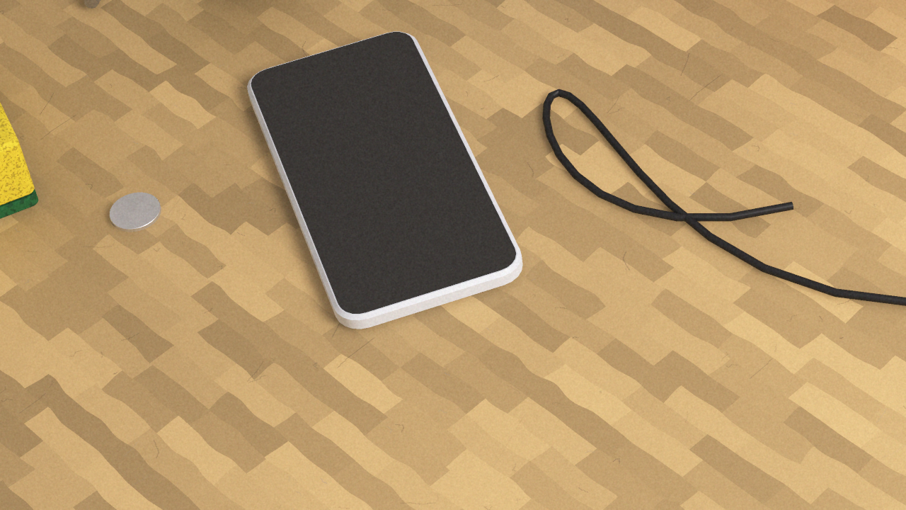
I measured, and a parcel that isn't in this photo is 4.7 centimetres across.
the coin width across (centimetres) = 2.1
